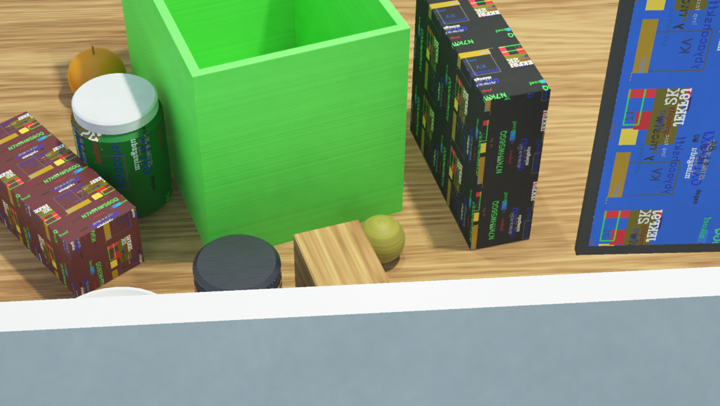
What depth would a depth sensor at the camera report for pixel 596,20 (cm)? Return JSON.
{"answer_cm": 147.8}

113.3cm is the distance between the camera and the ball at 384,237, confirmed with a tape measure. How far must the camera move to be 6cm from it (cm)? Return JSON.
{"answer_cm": 107.3}

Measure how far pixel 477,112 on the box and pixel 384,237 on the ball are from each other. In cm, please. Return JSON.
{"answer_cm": 14.8}

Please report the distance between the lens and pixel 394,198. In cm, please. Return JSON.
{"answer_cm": 120.4}

